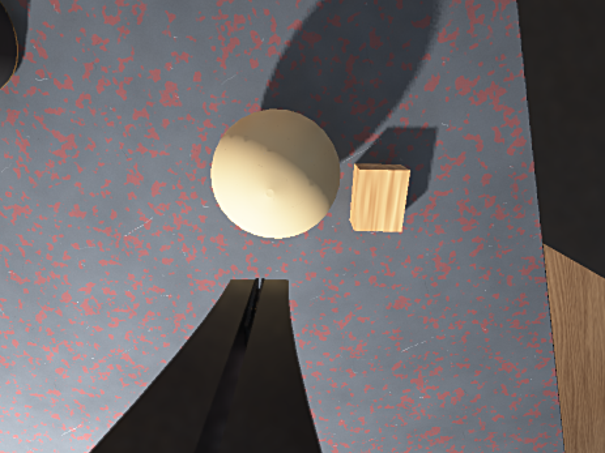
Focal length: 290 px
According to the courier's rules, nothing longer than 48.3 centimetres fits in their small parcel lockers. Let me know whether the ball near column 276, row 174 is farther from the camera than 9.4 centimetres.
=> yep
